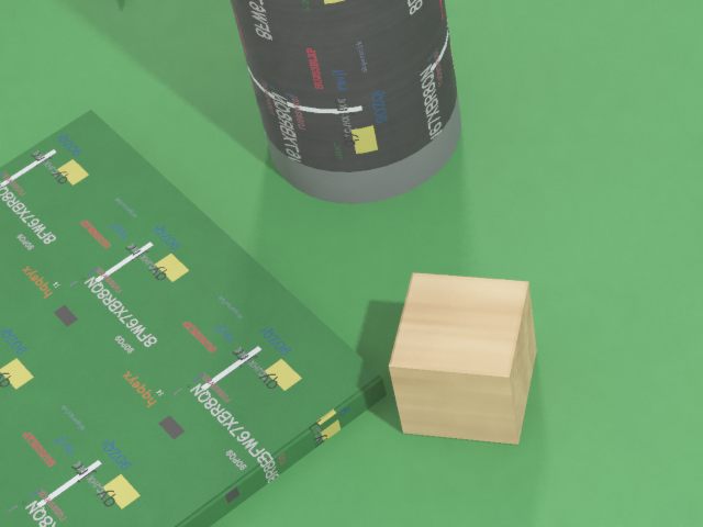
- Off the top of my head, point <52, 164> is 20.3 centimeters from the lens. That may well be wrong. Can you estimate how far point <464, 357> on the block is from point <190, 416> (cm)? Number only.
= 8.4
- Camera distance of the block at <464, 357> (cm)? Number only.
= 49.3
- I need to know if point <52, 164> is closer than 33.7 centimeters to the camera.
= Nope.
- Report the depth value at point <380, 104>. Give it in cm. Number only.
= 54.8
